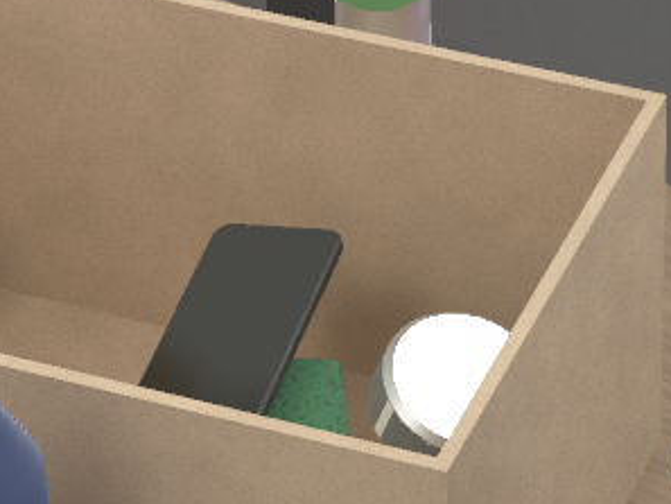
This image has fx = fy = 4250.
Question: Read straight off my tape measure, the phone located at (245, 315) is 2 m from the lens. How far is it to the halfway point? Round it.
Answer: 1 m

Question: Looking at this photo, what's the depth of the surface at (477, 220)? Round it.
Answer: 2.1 m

